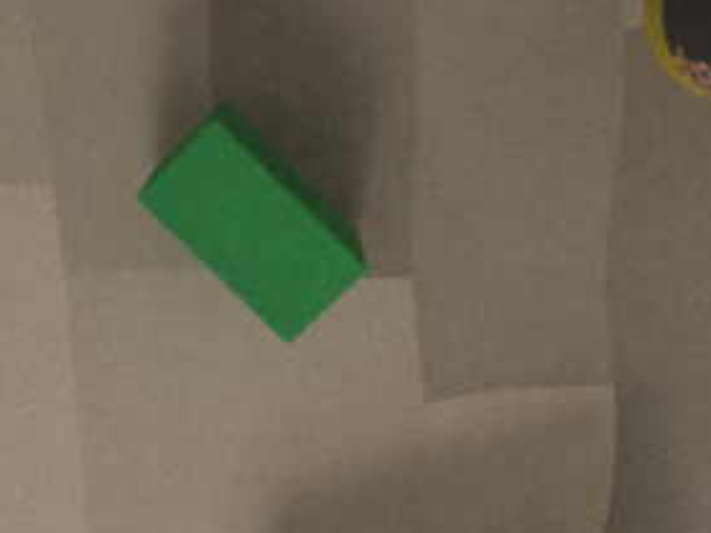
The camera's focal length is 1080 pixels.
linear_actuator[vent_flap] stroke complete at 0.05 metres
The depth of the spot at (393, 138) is 0.308 metres.
